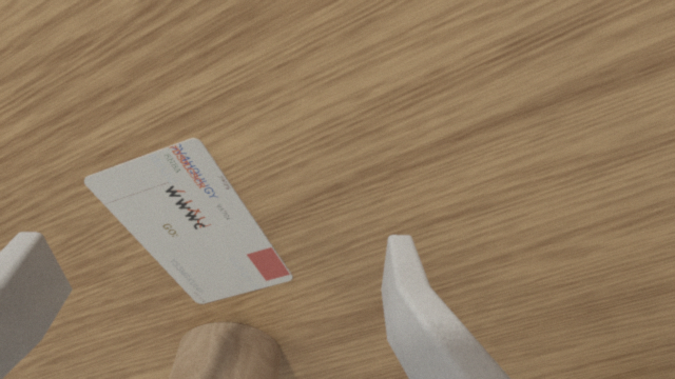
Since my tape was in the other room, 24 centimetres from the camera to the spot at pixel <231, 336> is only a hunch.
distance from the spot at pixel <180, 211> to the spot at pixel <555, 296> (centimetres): 19
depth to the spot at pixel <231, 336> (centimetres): 22
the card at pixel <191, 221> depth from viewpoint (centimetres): 19
